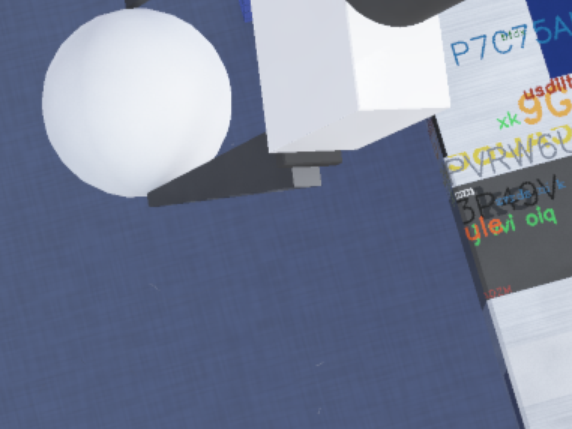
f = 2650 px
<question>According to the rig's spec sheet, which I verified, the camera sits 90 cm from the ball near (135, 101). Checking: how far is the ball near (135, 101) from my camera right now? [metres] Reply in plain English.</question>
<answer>Depth: 0.9m.</answer>
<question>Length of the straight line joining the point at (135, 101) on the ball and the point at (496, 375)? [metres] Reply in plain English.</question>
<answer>Straight line: 1.201m.</answer>
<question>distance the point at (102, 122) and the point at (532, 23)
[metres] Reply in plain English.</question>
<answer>0.414m</answer>
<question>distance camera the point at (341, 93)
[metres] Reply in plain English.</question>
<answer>0.761m from the camera.</answer>
